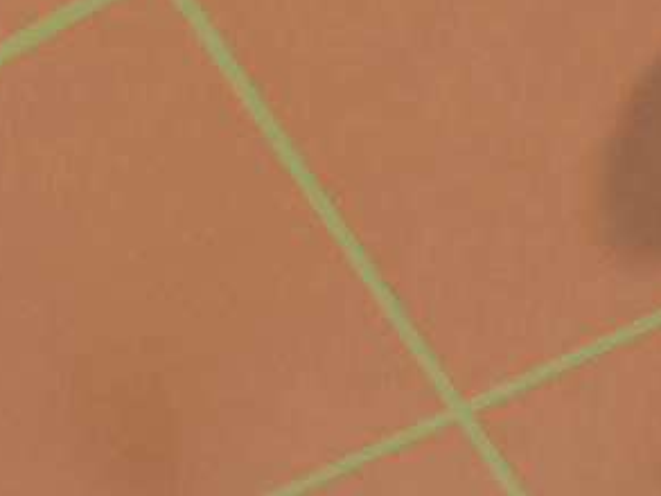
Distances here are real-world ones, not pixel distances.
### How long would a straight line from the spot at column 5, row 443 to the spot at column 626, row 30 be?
about 2.3 inches

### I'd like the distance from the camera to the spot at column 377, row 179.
about 3.9 inches

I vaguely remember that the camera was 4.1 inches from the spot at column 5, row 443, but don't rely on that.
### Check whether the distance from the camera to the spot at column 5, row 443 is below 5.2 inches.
yep

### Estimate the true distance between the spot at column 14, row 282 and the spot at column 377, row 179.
about 1.1 inches

